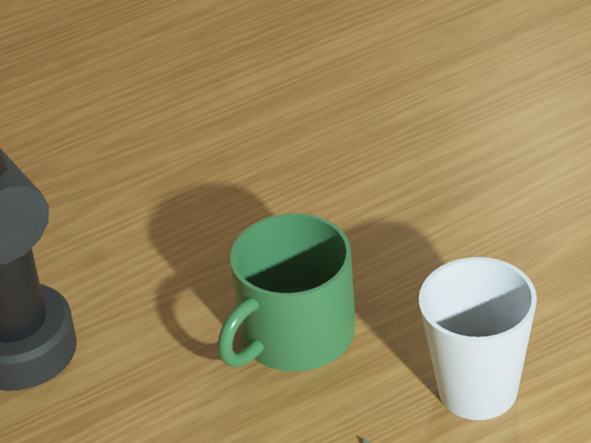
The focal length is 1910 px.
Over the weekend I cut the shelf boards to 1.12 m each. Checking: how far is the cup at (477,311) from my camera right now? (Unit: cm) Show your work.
True size ~ 10.9 cm
Edges: (454, 413), (485, 258)
Apparent size = sqrt((485 - 454)**2 + (413 - 258)**2) = 158 px
Distance from the camera = focal length * true size / apparent size = 1910 * 10.9 / 158 = 131.8 cm
